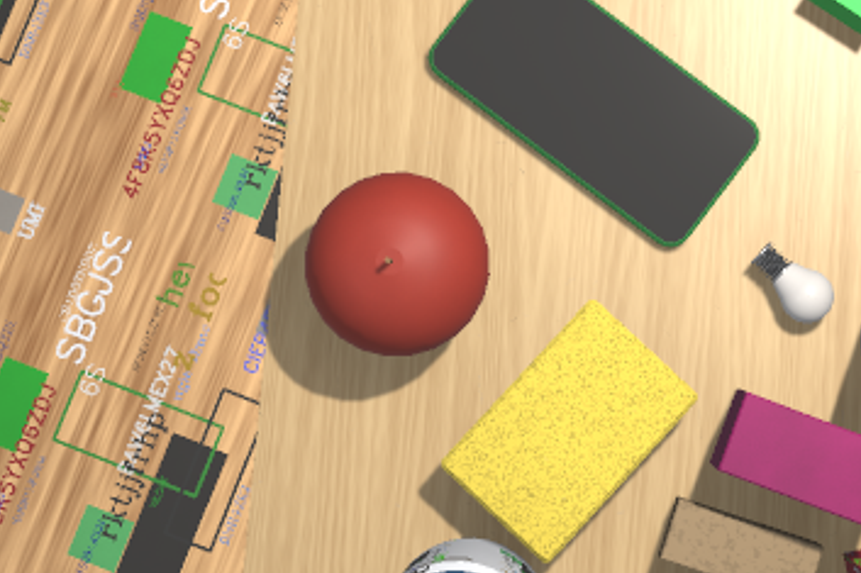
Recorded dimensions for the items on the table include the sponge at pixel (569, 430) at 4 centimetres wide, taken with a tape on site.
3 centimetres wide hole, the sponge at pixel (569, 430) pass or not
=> no
